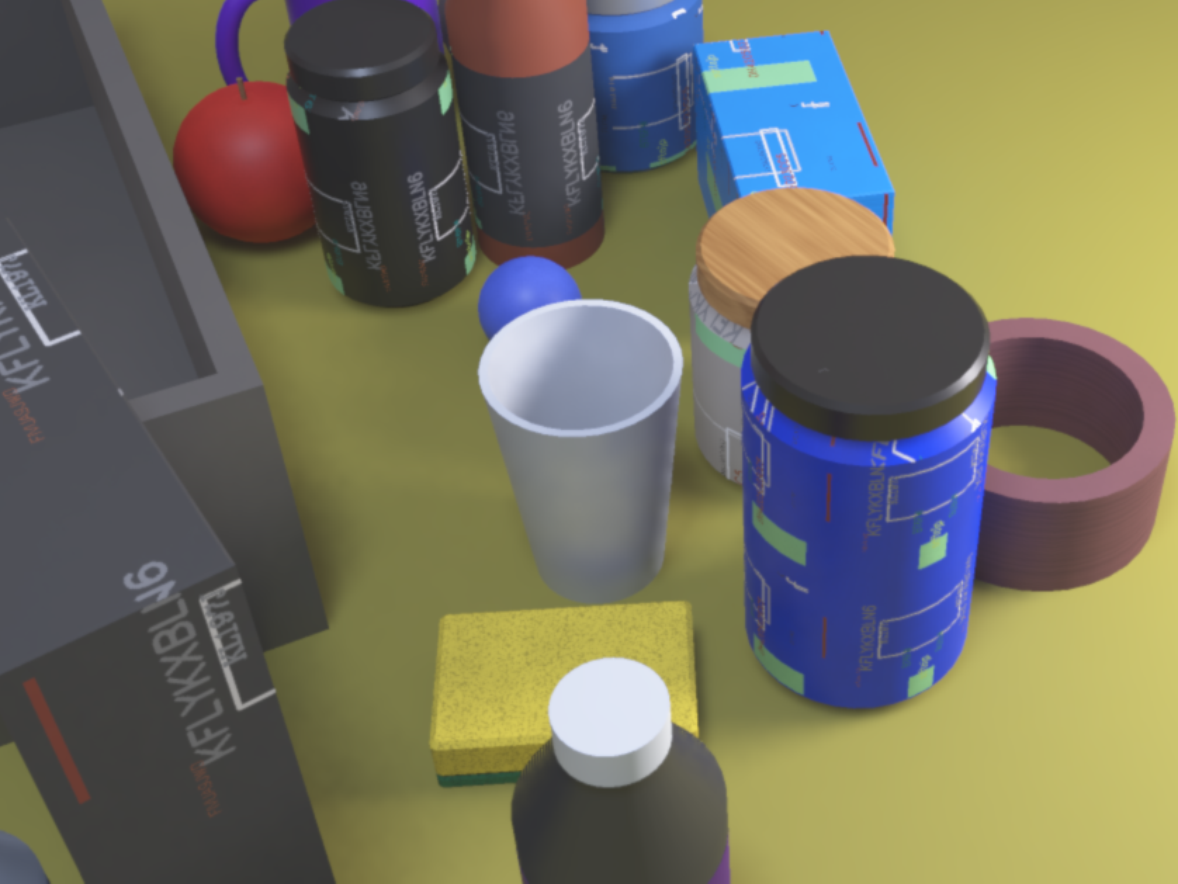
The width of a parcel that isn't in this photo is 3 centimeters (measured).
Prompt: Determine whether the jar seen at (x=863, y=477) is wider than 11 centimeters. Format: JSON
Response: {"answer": false}

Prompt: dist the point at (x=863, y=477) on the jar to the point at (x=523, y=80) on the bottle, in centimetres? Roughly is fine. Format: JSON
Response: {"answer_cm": 27}

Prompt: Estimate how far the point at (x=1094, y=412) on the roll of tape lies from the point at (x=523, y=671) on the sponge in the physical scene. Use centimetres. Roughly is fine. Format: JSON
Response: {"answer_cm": 25}

